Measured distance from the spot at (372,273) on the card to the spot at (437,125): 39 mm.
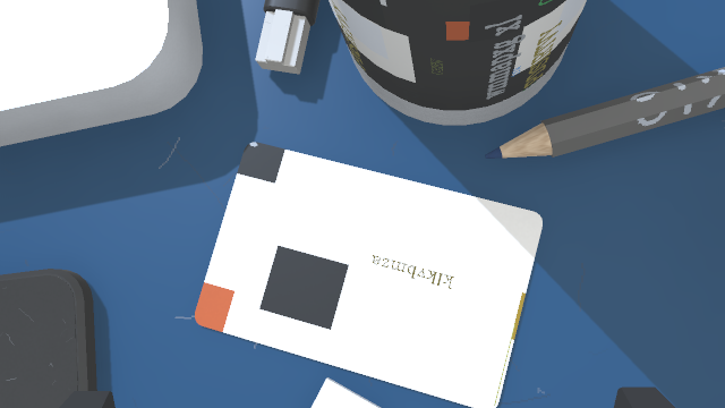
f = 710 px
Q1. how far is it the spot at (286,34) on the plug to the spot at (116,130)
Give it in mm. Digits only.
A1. 51

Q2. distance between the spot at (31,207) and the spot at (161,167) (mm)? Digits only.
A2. 36

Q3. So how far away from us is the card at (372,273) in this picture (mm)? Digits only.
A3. 166

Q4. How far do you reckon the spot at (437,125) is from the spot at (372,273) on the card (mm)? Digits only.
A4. 39

